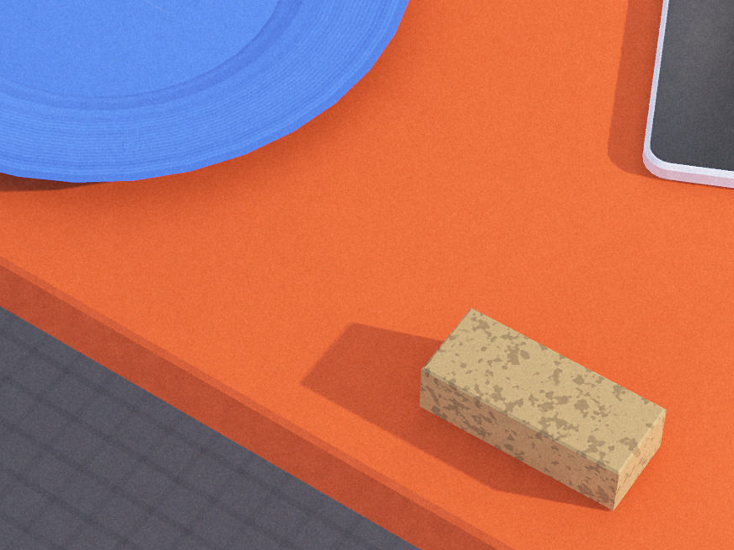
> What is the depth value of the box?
About 0.847 m
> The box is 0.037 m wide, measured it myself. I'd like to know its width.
0.037 m
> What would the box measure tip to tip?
About 0.078 m
